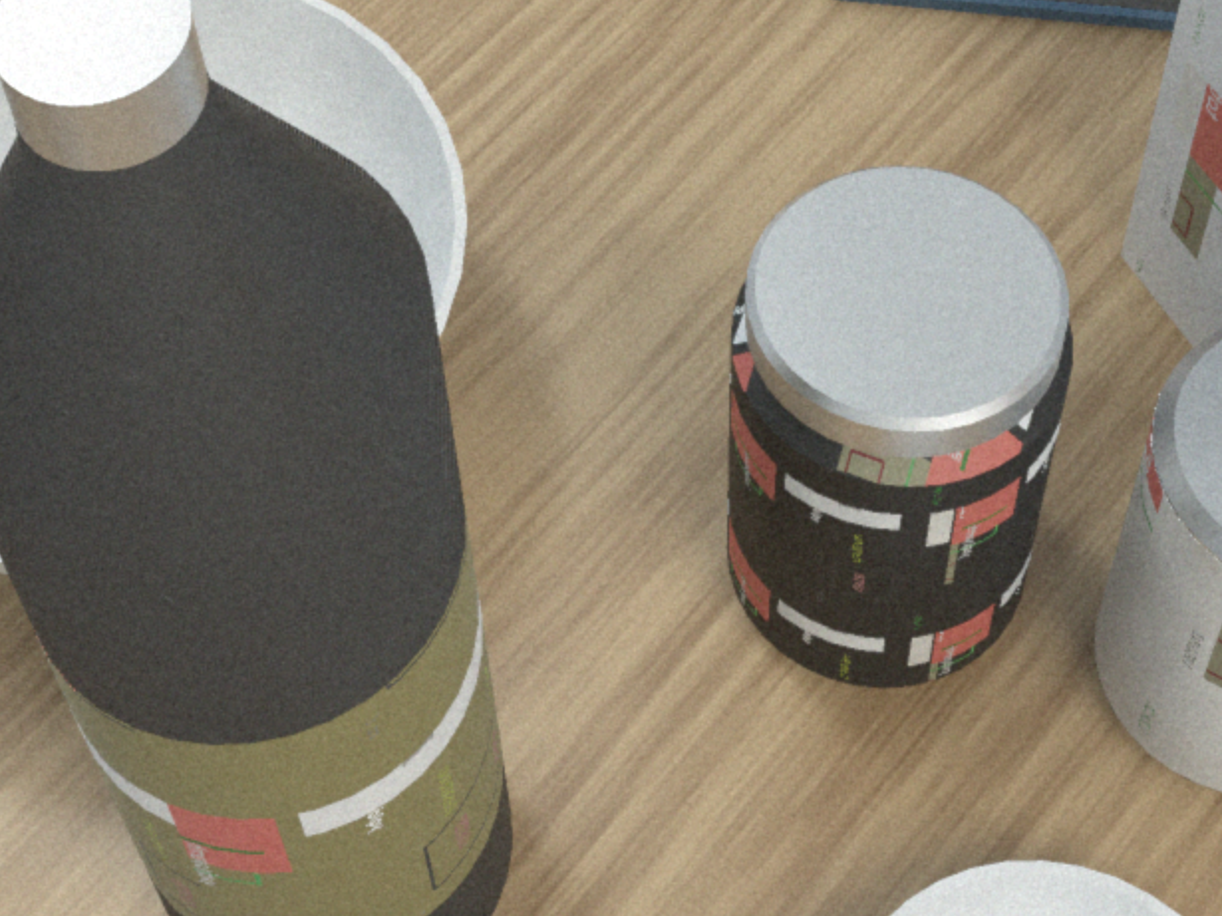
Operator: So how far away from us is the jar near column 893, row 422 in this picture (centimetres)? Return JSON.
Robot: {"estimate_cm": 53.1}
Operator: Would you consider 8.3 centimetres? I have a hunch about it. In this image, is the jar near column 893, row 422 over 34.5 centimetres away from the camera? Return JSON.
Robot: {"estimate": true}
